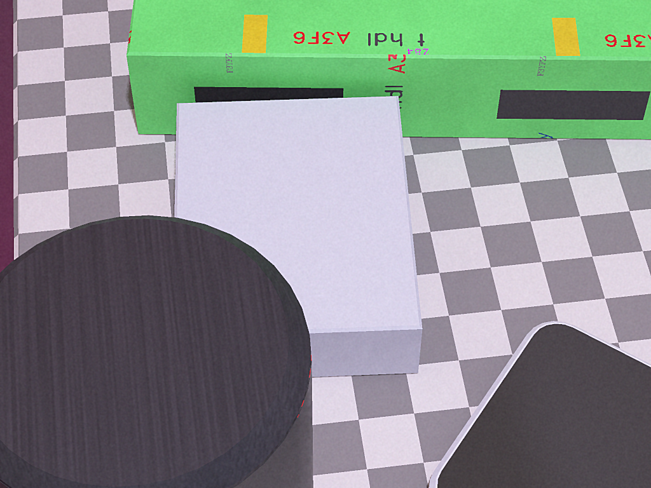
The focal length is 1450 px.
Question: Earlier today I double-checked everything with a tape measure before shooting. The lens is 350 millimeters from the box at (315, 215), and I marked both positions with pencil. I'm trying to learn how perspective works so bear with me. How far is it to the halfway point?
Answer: 175 millimeters

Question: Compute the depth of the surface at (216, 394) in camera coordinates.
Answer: 221 millimeters

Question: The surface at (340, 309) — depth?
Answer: 333 millimeters

